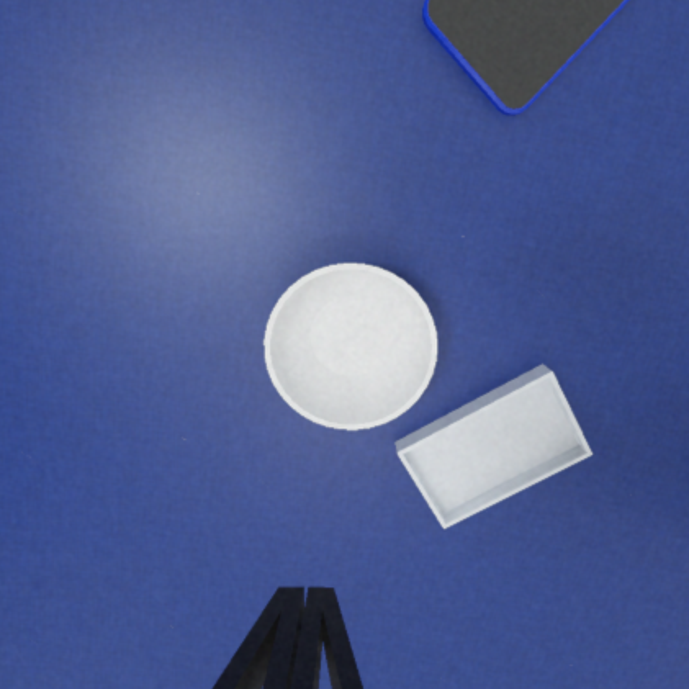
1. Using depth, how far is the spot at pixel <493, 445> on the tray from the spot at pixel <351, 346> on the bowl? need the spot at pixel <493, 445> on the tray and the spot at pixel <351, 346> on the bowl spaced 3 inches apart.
approximately 4.7 inches
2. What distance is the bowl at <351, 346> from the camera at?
approximately 11.4 inches
